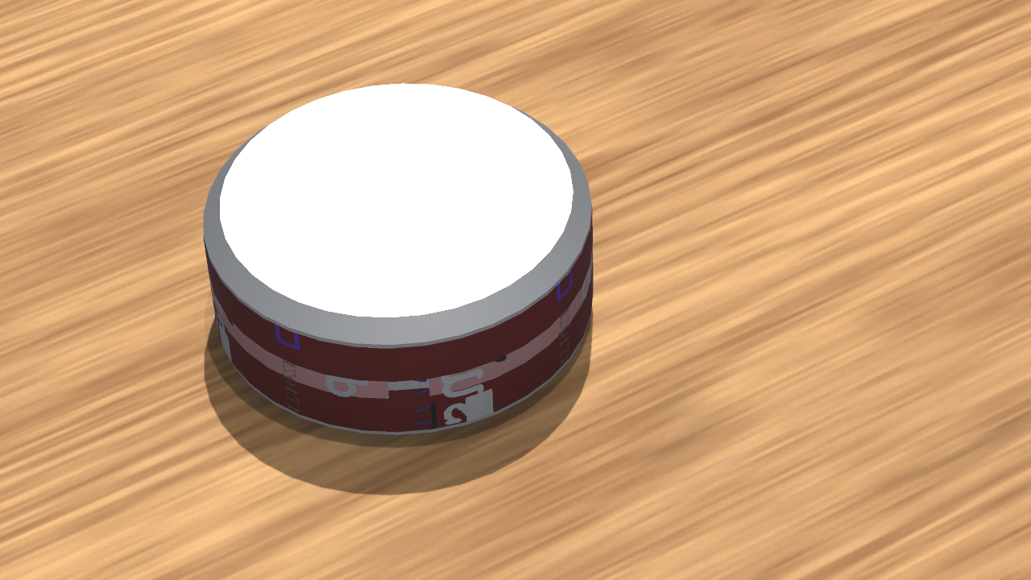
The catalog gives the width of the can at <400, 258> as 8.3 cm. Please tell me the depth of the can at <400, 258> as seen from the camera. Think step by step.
Physical size ≈ 8.3 cm (your figure)
Edges: (207, 261), (592, 257)
Size in the image = √((592 − 207)² + (261 − 257)²) = 385 px
Focal length ≈ 2610 px
Distance from the camera = focal length × physical size ÷ size in the image = 2610 × 8.3 ÷ 385 = 56.3 cm
